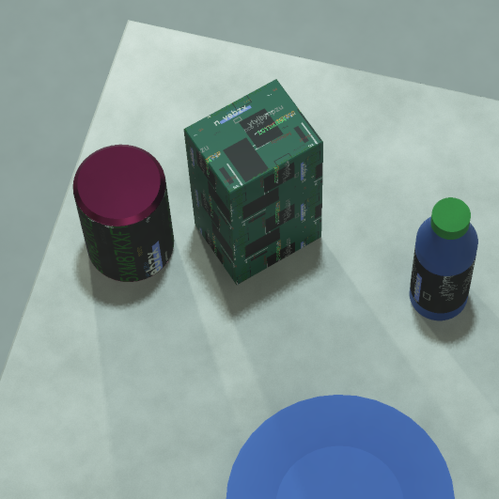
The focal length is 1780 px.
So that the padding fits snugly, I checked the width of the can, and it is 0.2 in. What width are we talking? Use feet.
That 0.2 in doesn't fit this picture. I'd estimate 0.2 feet.

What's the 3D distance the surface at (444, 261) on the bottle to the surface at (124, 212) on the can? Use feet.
0.8 feet

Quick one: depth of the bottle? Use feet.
4.5 feet

